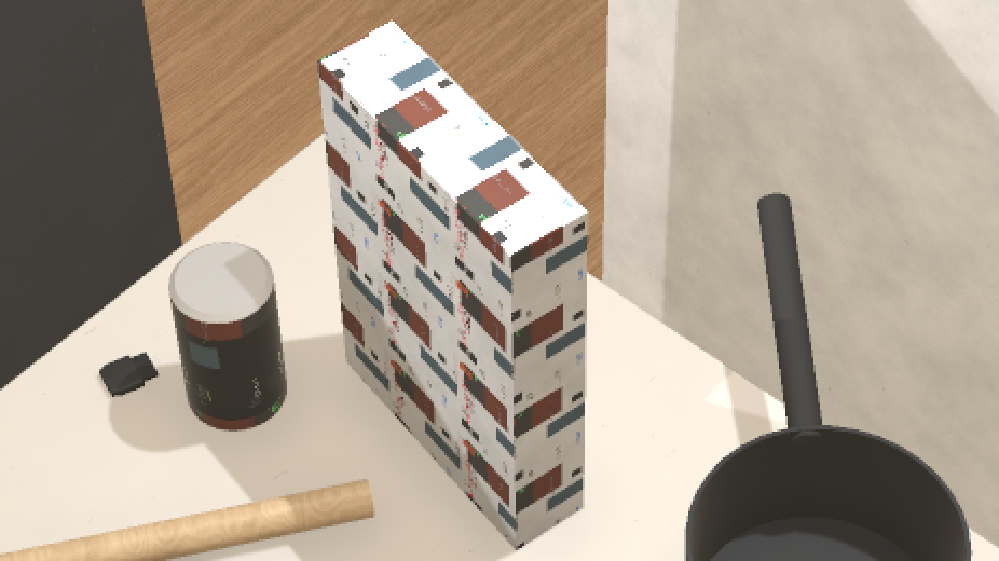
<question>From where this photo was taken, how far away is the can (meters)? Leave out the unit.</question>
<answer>1.7</answer>
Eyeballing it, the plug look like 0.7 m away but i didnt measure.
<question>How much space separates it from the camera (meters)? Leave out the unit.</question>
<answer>1.8</answer>
